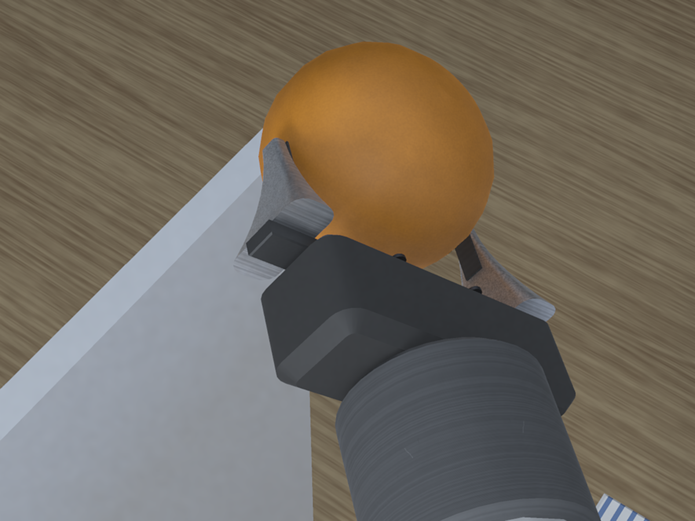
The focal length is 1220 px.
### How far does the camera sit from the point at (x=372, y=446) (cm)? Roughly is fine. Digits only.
33

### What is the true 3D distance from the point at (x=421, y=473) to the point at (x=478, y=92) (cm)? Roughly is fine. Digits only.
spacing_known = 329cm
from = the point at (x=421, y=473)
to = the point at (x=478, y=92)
329

